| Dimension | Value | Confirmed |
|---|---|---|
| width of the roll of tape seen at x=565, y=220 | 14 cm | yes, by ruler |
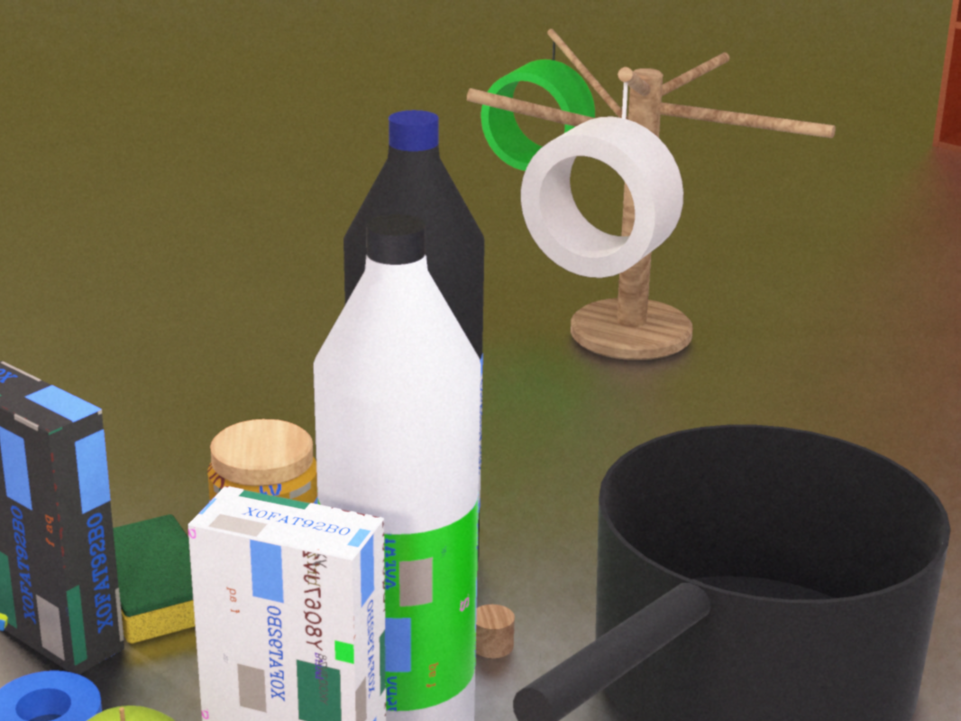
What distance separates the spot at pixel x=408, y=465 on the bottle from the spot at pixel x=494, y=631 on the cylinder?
26 cm

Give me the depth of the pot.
131 cm from the camera.

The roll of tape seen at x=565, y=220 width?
No need to estimate: it's 14 cm.

